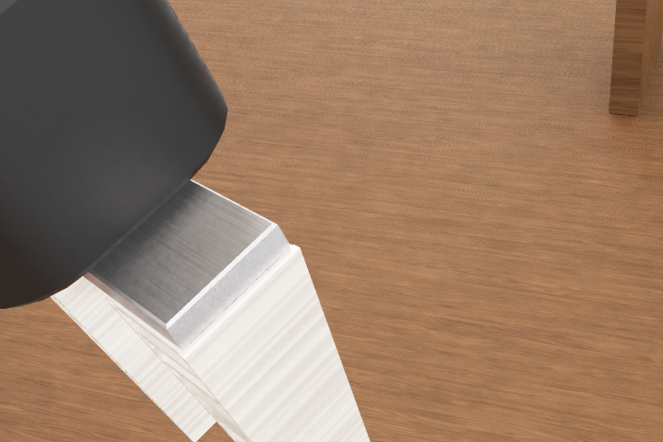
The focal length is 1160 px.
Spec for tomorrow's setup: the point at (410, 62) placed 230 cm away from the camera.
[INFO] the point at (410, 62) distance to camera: 297.1 cm
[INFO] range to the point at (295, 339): 19.1 cm
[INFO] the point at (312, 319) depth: 19.2 cm
